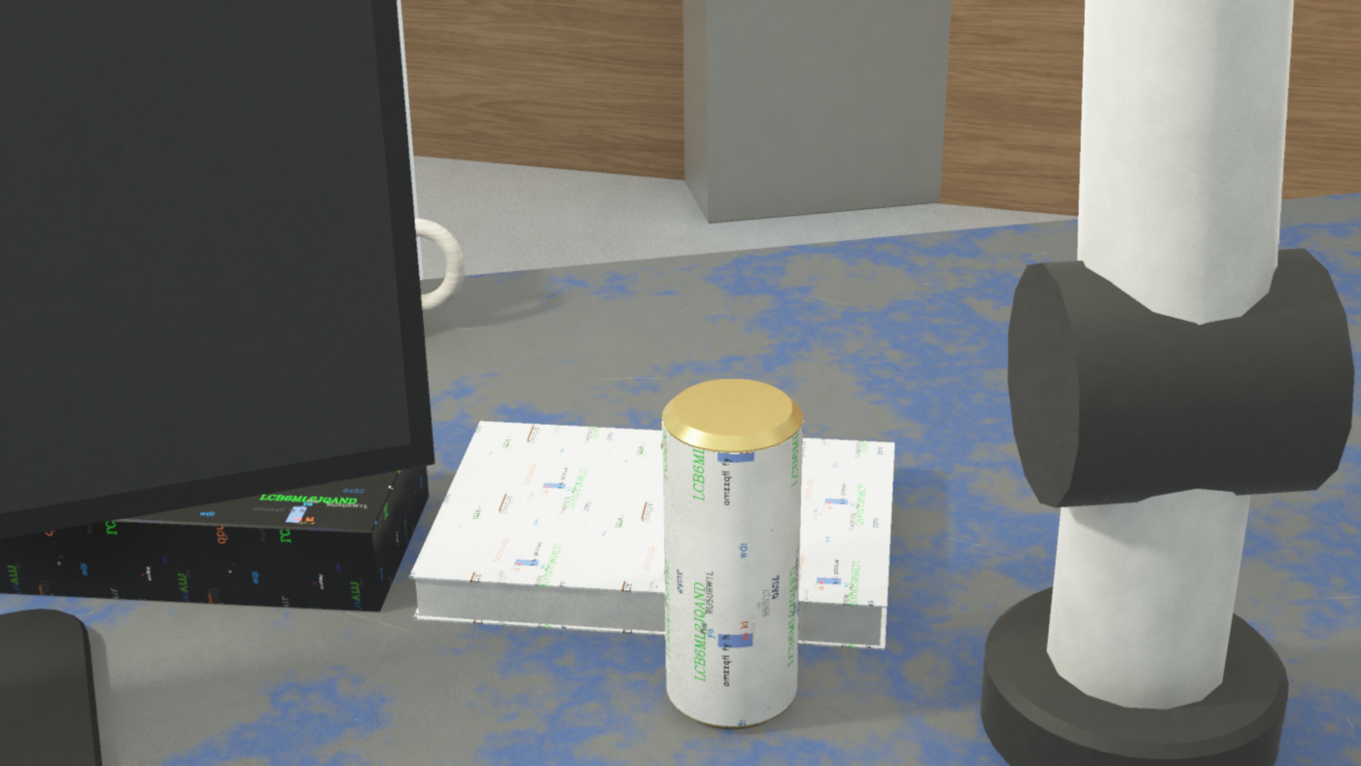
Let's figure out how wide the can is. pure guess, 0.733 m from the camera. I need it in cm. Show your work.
Distance ≈ 71.0 cm
Endpoints: (664, 554), (799, 554)
Span in the image = 799 - 664 = 135 px
Focal length ≈ 1850 px
Physical span = distance · span in the image / focal length = 71.0 · 135 / 1850 = 5.2 cm
